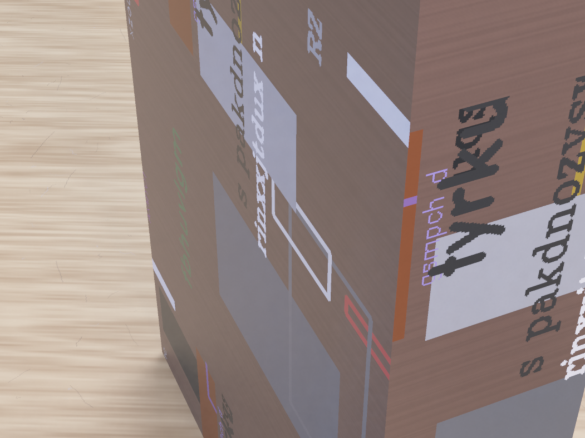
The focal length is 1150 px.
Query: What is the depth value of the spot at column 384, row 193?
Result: Approximately 0.224 m.
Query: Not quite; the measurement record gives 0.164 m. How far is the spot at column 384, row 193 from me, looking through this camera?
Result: 0.164 m.
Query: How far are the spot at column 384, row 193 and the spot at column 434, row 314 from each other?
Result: I get 0.024 m.
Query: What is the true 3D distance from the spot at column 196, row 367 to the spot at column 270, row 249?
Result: Straight line: 0.105 m.
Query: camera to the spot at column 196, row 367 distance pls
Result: Depth: 0.32 m.
